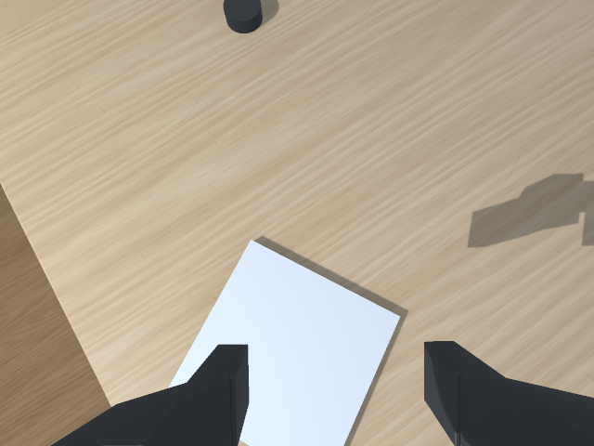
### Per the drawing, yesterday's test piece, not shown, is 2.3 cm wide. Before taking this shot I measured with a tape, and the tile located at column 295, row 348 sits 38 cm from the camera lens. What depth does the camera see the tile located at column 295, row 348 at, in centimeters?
38 centimeters

